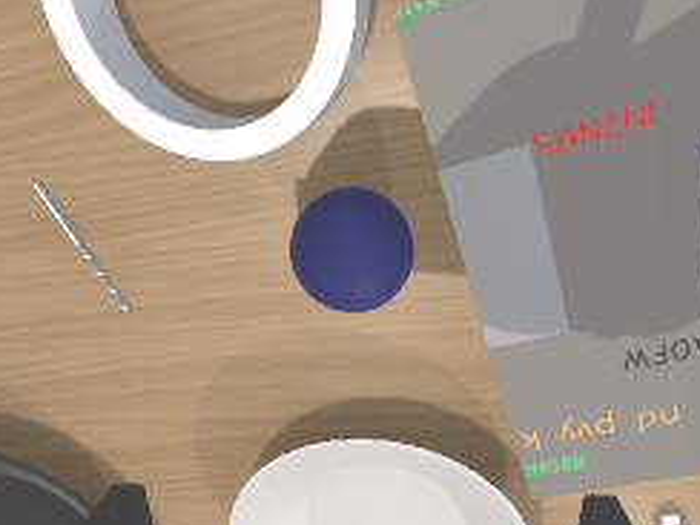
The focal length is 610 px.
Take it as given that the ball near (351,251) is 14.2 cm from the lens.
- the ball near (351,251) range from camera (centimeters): 14.2
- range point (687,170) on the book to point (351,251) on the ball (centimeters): 7.5
